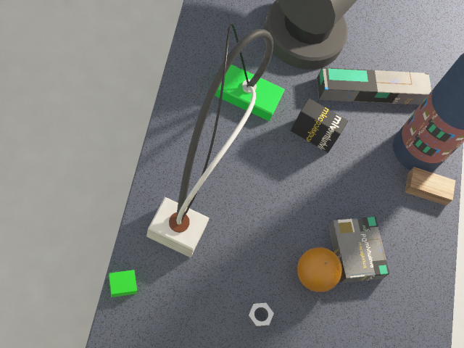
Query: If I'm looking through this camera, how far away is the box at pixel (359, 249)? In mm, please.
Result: 1076 mm.
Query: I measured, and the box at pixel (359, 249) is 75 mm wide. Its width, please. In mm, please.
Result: 75 mm.
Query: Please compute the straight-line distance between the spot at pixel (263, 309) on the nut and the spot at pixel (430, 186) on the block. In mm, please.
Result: 346 mm.
